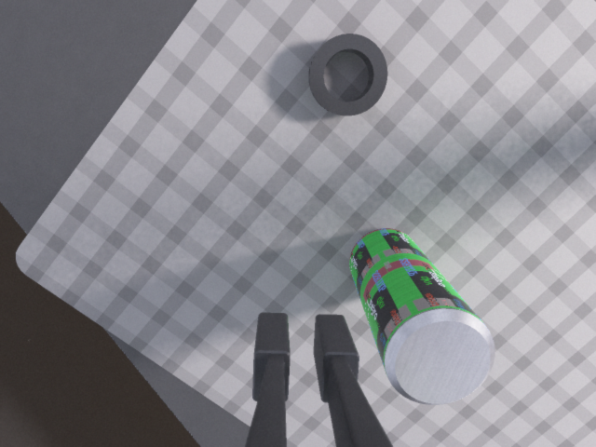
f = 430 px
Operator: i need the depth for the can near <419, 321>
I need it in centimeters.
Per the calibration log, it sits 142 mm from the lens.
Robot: 14.2 cm.
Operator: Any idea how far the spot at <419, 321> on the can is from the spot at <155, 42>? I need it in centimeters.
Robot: 17.2 cm.
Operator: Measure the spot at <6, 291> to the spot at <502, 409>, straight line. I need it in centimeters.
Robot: 48.6 cm.
